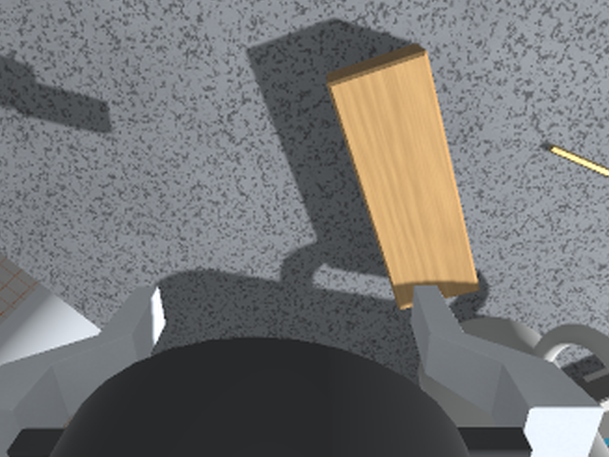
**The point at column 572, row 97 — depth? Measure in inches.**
It's about 7.5 inches away.

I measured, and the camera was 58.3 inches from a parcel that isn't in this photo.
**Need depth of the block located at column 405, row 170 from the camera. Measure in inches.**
Roughly 7.2 inches from the viewpoint.

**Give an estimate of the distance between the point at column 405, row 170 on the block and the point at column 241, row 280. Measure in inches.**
4.4 inches or so.

